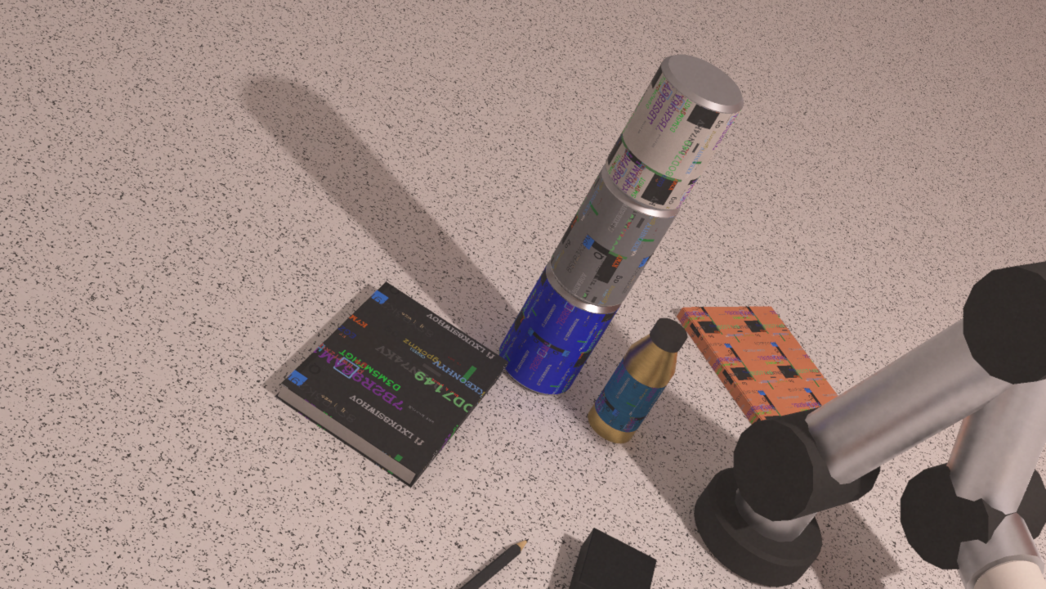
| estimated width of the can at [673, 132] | 0.07 m |
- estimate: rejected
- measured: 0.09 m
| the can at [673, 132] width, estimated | 0.09 m |
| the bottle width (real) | 0.05 m |
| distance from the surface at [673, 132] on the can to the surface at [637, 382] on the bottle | 0.29 m |
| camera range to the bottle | 1.74 m |
